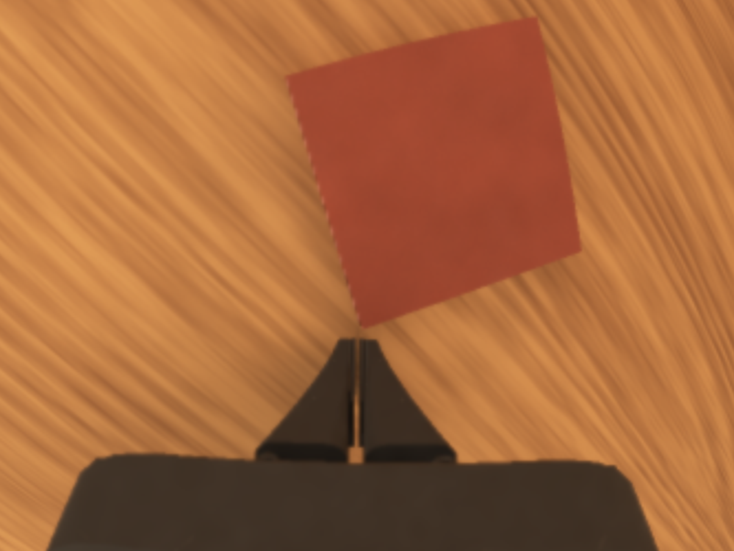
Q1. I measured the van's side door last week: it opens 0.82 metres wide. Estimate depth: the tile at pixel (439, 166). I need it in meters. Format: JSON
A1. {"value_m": 0.149}

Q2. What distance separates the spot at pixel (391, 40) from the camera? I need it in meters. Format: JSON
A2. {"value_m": 0.142}

